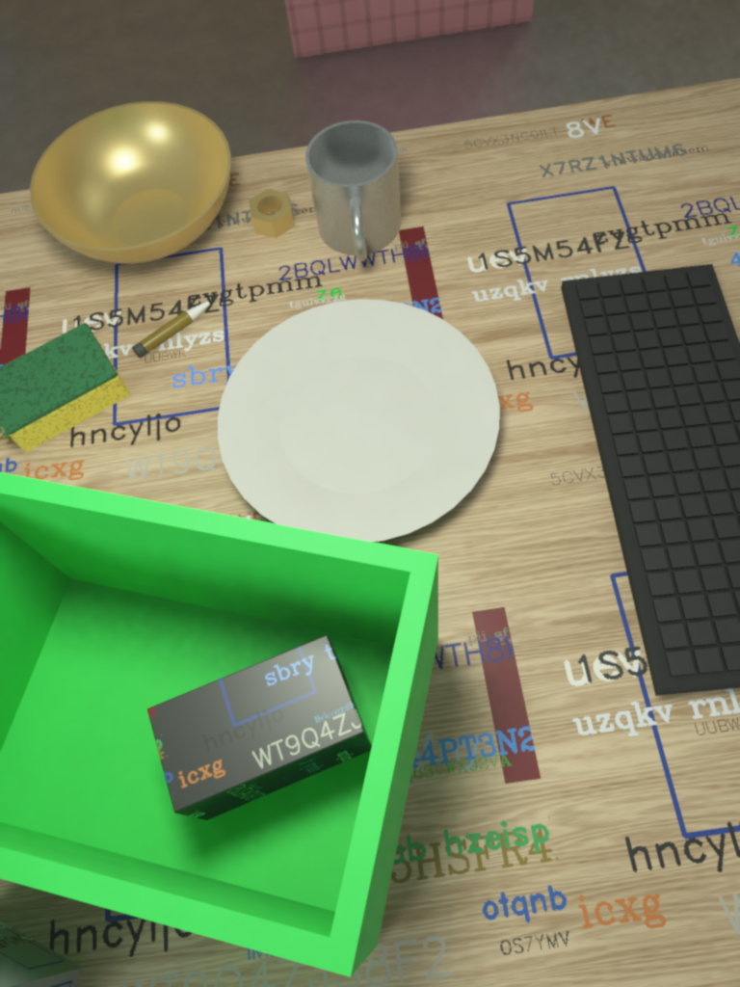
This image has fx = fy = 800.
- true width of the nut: 4 cm
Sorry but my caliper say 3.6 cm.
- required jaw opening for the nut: 3.6 cm
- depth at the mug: 60.9 cm
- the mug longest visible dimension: 10.4 cm
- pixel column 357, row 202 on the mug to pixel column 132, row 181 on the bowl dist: 24.2 cm
